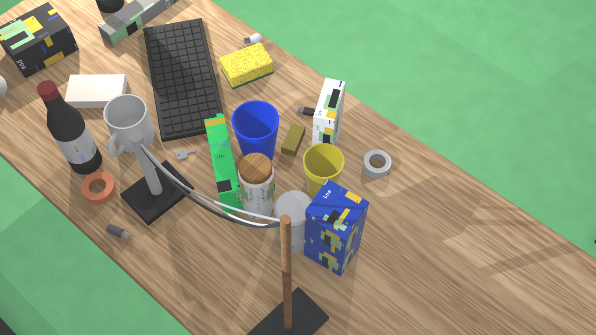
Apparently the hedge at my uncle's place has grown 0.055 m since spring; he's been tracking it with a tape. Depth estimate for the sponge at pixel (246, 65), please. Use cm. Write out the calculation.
Physical size ≈ 10.2 cm
Edges: (224, 74), (269, 56)
Size in pixels = √((269 − 224)² + (74 − 56)²) = 48 px
Focal length ≈ 630 px
Depth = focal length × physical size ÷ size in pixels = 630 × 10.2 ÷ 48 = 133.9 cm
